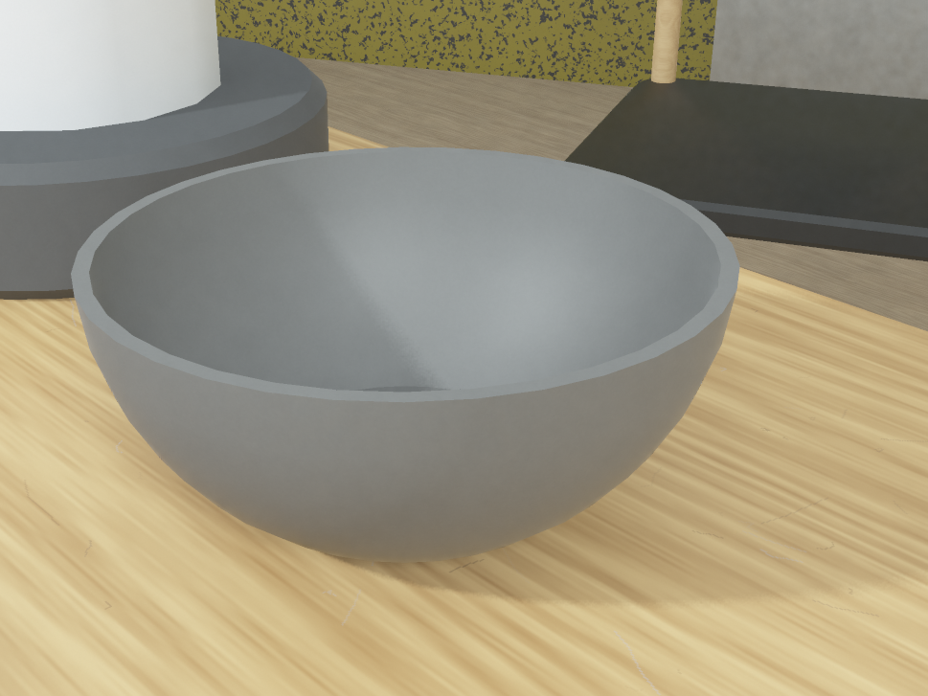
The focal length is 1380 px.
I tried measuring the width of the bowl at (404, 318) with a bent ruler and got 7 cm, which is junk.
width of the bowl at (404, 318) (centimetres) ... 9.8
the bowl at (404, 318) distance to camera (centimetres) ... 28.9
